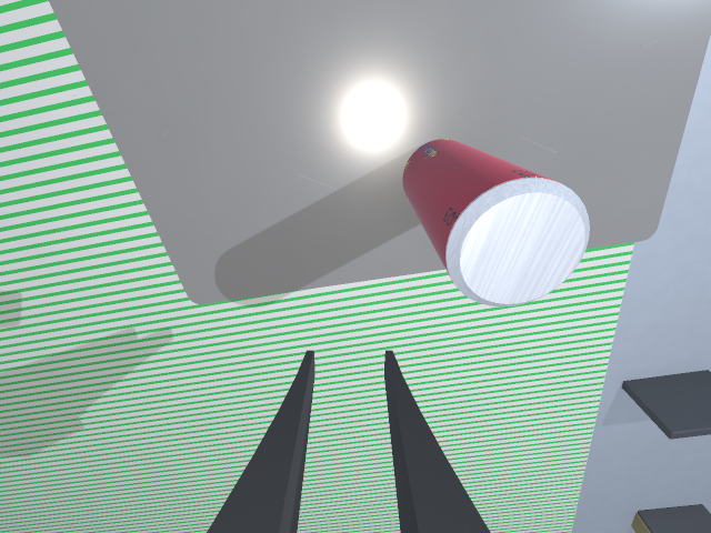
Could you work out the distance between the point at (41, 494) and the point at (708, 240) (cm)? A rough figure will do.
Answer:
182 cm
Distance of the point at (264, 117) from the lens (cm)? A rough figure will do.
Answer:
22 cm
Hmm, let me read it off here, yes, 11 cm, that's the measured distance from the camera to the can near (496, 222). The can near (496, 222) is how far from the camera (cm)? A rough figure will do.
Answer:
11 cm
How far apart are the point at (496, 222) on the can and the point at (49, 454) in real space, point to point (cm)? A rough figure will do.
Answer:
52 cm
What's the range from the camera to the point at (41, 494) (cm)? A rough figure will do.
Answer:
41 cm
